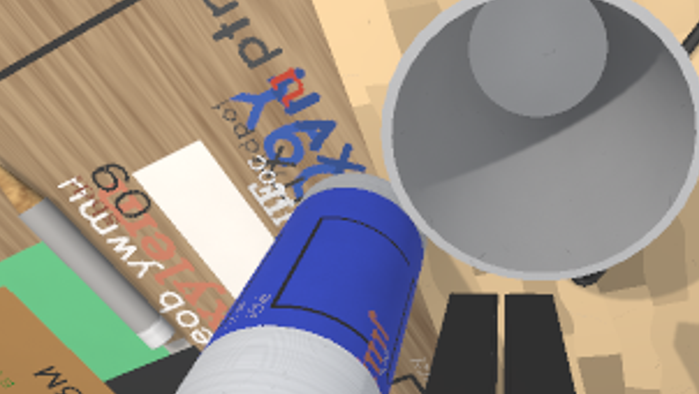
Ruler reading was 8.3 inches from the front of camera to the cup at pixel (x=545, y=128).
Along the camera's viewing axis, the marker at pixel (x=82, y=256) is 11.3 inches out.
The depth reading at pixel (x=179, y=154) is 10.5 inches.
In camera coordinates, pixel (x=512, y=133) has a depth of 8.2 inches.
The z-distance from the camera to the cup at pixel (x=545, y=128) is 8.3 inches.
